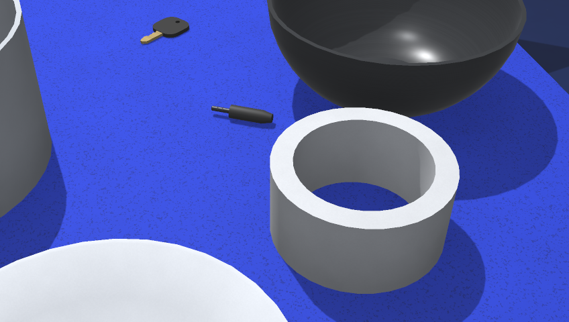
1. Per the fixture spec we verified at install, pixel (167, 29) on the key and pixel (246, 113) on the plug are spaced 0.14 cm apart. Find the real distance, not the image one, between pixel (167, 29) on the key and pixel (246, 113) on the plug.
I think there's been a mix-up: it looks like 0.14 m, not 0.14 cm.
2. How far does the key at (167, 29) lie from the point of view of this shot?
Looks like 0.56 m.
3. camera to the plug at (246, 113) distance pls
About 0.46 m.
